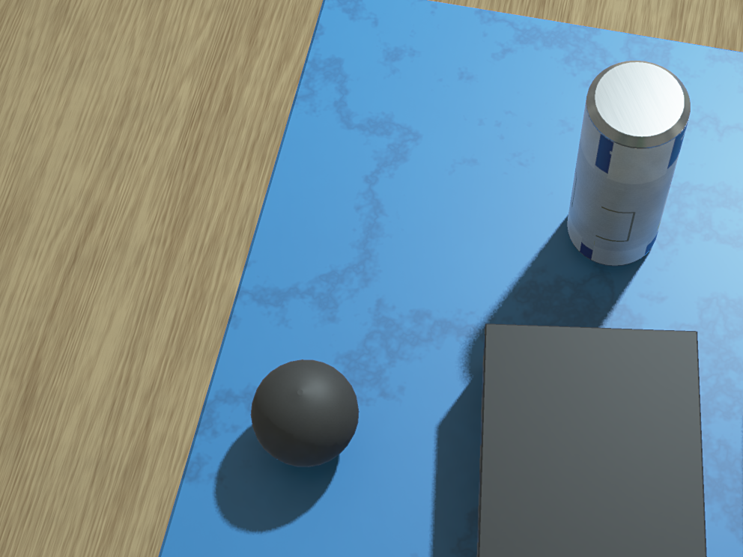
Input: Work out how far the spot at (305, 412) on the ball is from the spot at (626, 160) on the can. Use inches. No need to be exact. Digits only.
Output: 8
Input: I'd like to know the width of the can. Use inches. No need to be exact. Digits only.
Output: 2
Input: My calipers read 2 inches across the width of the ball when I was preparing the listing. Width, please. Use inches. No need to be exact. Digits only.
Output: 2
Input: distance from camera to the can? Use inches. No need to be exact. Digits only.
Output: 26
